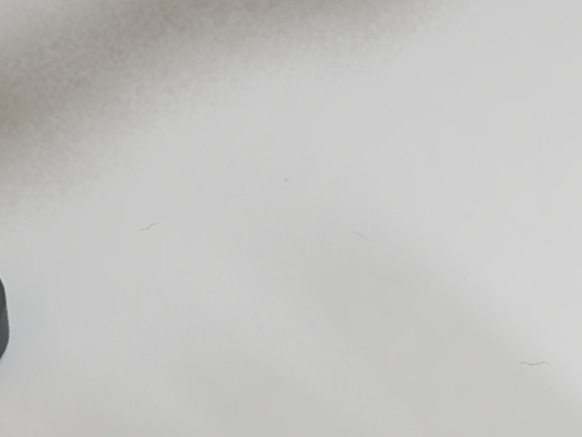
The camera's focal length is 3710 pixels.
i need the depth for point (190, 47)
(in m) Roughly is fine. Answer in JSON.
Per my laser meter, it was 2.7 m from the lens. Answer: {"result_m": 2.7}
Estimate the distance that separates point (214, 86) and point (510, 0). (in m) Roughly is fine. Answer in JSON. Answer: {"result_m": 0.2}
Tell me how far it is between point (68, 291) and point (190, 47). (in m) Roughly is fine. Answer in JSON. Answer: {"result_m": 0.3}
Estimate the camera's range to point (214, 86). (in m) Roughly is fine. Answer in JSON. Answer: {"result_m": 2.7}
